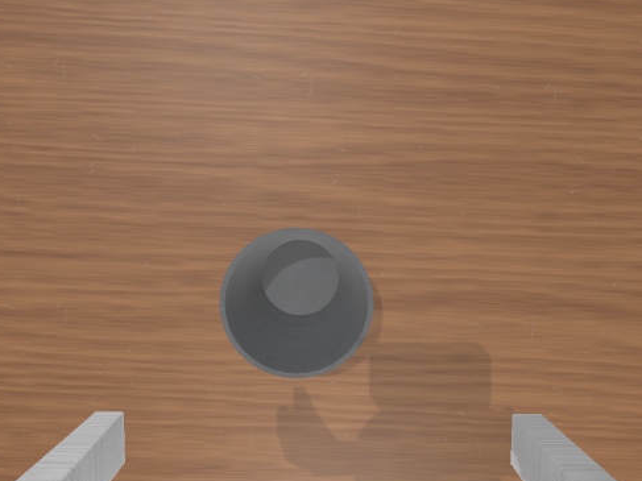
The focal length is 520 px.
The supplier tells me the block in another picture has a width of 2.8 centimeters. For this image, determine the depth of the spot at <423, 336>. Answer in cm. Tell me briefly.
About 38.1 centimeters from the camera.
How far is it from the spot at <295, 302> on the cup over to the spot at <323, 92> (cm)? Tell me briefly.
14.8 centimeters or so.
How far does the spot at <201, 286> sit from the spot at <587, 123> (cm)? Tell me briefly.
Looks like 29.5 centimeters.
